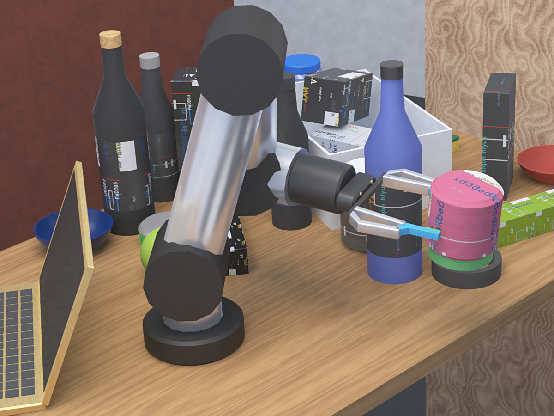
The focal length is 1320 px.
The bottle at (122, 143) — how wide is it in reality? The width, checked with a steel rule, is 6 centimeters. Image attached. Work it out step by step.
Actual size ≈ 6.0 cm (as stated)
Answer: 6.0 cm
